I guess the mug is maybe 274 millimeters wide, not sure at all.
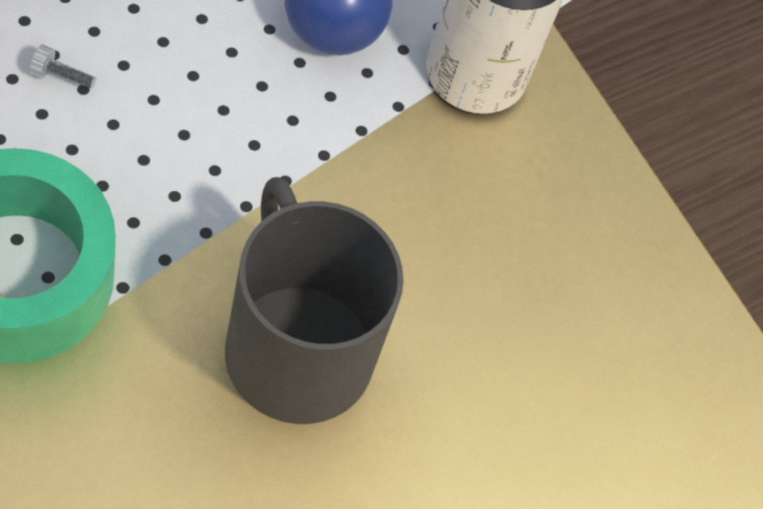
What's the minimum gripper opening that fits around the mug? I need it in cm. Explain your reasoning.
Distance from the camera ~ 91.3 cm
Endpoints: (236, 284), (386, 335)
Span in the image = sqrt((386 - 236)**2 + (335 - 284)**2) = 158 px
Focal length ~ 1760 px
True span = distance from the camera * span in the image / focal length = 91.3 * 158 / 1760 = 8.2 cm
